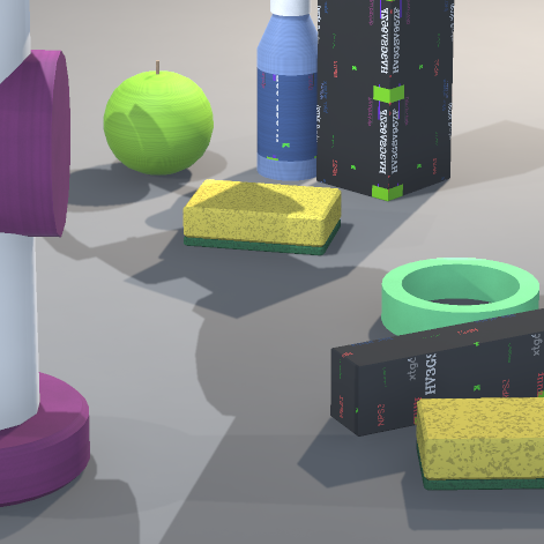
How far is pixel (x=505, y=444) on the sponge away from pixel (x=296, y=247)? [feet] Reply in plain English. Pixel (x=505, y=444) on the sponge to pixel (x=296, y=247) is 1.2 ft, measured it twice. I get 1.2 ft.
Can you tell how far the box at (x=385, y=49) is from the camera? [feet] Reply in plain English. 6.1 ft.
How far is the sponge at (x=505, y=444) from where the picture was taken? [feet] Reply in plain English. The depth is 4.8 ft.
